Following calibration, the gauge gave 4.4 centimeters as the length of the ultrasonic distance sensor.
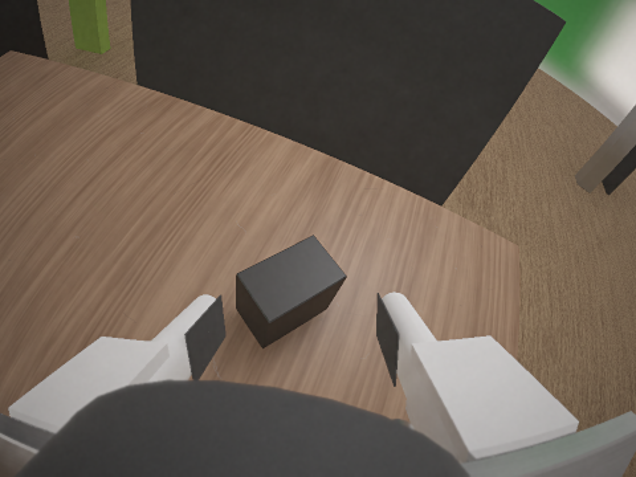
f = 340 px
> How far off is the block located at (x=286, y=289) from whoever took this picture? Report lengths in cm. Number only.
19.4
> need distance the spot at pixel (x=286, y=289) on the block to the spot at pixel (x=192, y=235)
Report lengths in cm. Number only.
11.1
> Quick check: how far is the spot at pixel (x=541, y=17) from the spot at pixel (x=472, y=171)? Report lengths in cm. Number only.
127.7
